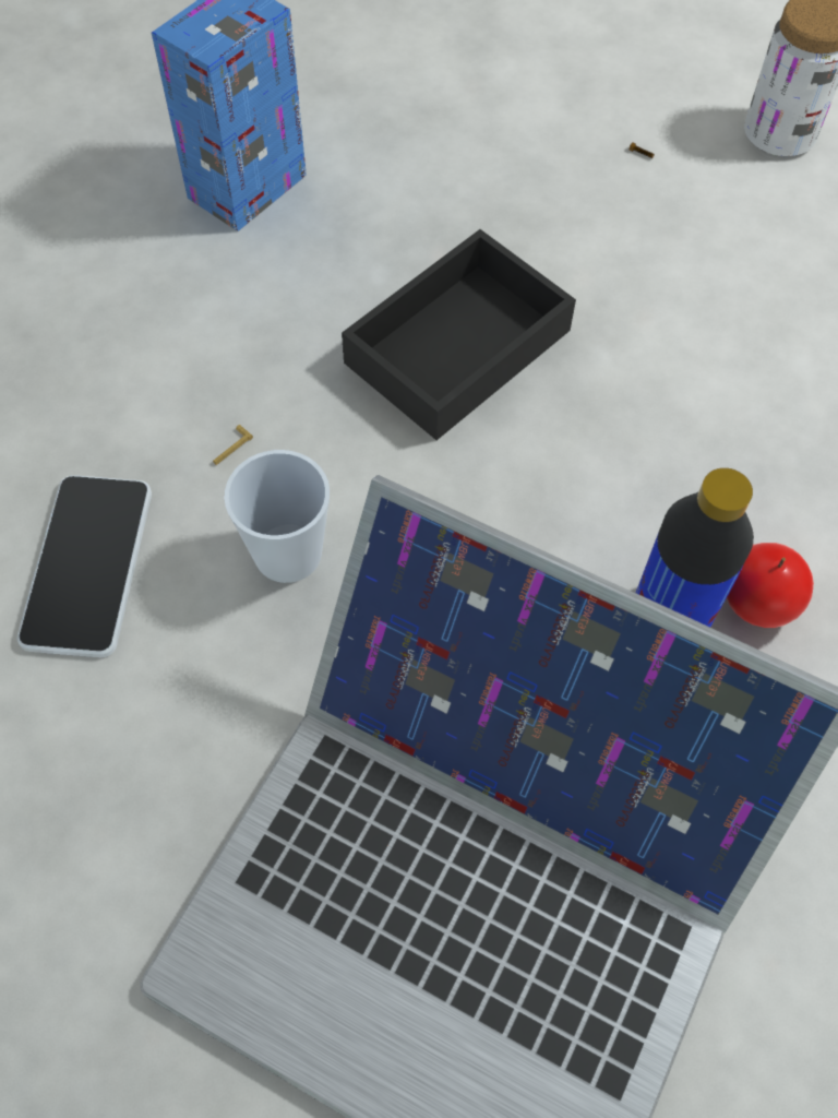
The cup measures 0.068 metres across.
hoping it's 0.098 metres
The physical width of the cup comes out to 0.068 metres.
